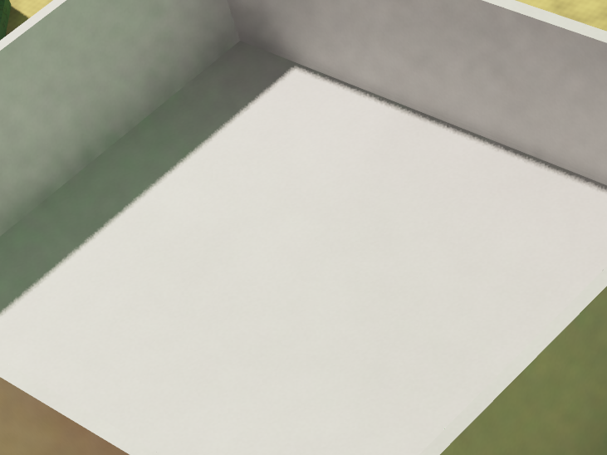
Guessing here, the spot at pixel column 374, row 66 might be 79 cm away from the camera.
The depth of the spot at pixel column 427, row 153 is 47 cm.
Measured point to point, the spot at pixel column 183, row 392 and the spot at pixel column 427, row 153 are 8 cm apart.
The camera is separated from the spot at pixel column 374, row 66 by 48 cm.
